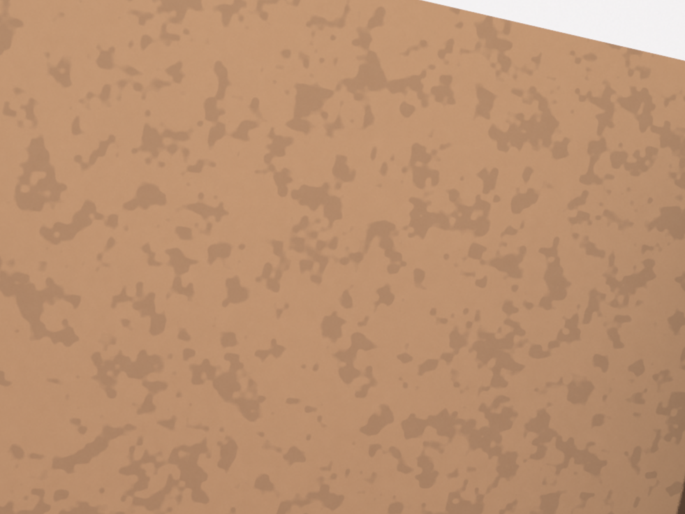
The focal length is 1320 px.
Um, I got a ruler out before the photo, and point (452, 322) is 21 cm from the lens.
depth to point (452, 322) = 21 cm
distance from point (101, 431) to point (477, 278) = 6 cm
